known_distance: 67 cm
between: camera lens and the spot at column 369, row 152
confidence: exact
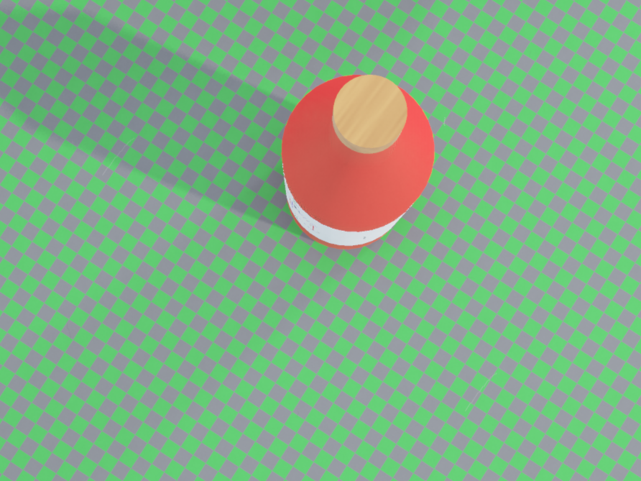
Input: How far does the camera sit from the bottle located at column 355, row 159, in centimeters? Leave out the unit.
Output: 70.7
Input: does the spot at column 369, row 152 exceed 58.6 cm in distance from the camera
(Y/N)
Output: Y
